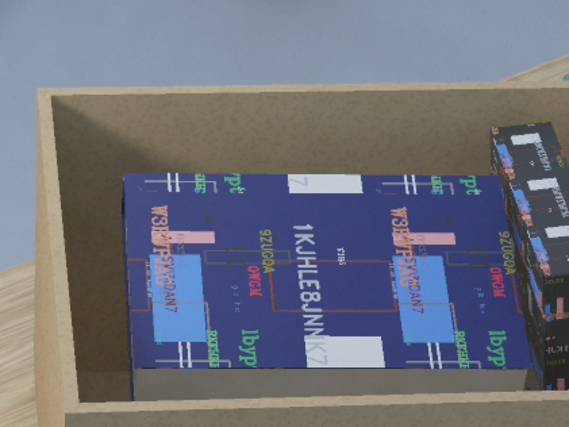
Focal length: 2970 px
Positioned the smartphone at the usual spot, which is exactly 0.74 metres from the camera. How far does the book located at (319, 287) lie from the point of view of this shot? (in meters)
Maybe 1.69 metres.
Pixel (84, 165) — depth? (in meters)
It's roughly 1.82 metres from the lens.
